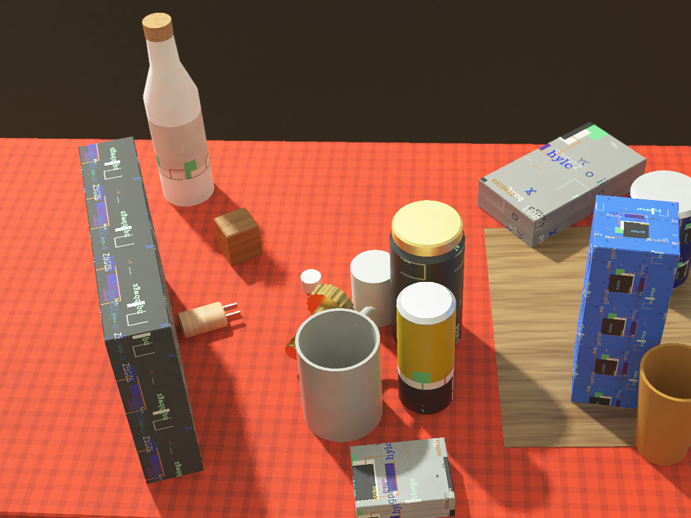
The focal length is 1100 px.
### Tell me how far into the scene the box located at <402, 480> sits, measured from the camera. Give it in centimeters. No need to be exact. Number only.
96

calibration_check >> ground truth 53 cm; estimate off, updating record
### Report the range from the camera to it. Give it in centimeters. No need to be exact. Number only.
53

